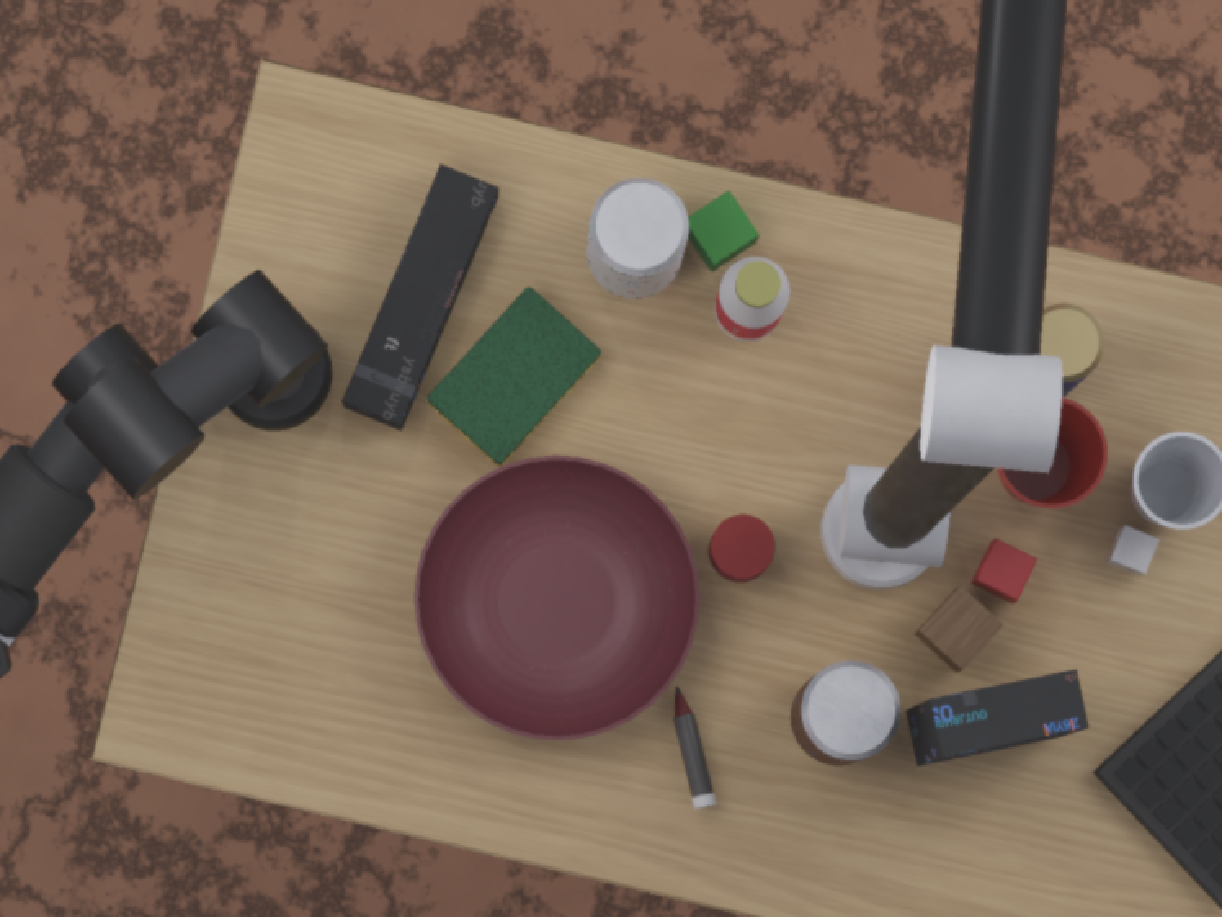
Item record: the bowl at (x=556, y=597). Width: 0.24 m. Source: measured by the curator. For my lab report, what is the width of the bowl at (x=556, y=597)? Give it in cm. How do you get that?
Actual span ≈ 24.0 cm (your figure)
There's nothing to calculate: the width is 24.0 cm.
